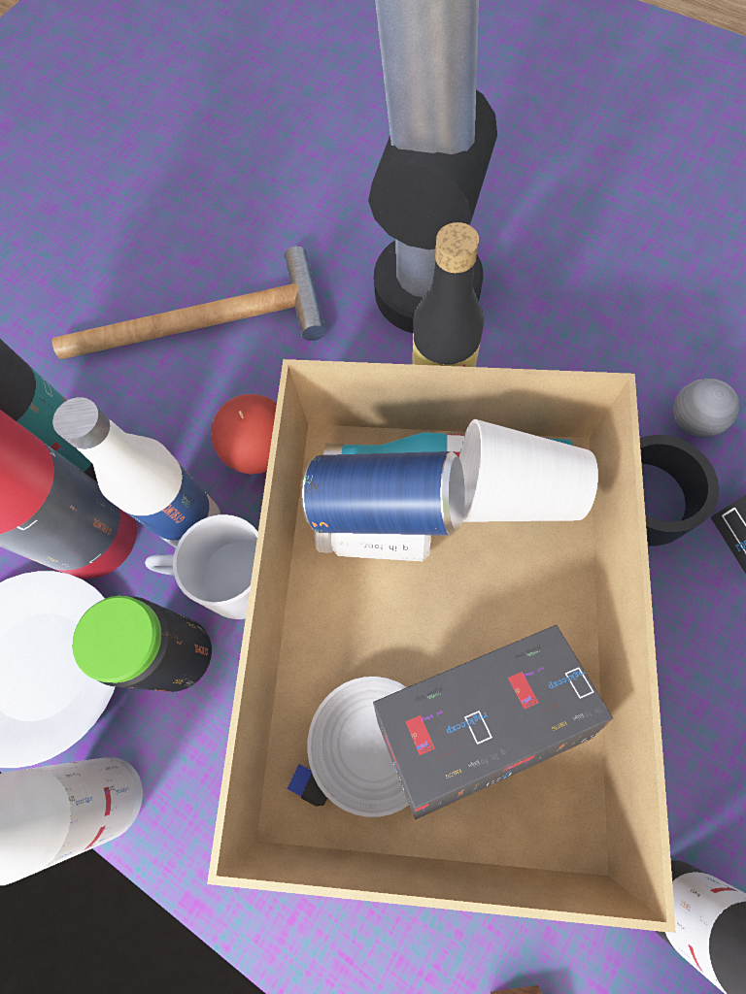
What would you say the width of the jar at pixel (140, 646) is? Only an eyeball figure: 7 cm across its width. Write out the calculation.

Depth ≈ 45.8 cm
Opposite edges: (138, 688), (146, 600)
Size in pixels = sqrt((146 - 138)^2 + (688 - 600)^2) = 88 px
Focal length ≈ 610 px
True size = depth * size in pixels / focal length = 45.8 * 88 / 610 = 6.6 cm
